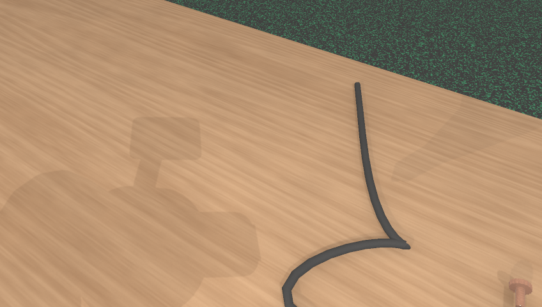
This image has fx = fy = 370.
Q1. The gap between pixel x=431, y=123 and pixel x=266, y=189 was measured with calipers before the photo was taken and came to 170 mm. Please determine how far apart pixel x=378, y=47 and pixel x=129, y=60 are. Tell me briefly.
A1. 1851 mm

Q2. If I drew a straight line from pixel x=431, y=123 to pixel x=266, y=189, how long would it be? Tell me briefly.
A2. Straight line: 170 mm.

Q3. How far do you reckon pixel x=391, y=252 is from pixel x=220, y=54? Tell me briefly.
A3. 286 mm

